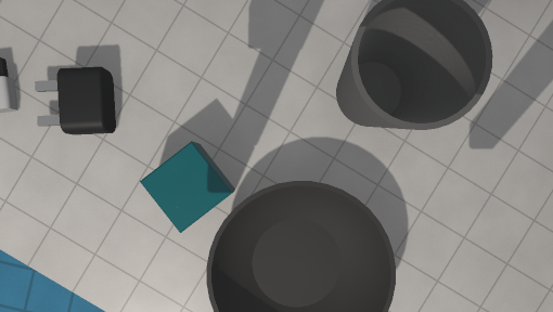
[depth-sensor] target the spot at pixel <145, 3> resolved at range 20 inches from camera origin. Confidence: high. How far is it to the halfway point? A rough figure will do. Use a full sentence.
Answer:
It works out to 10 inches.
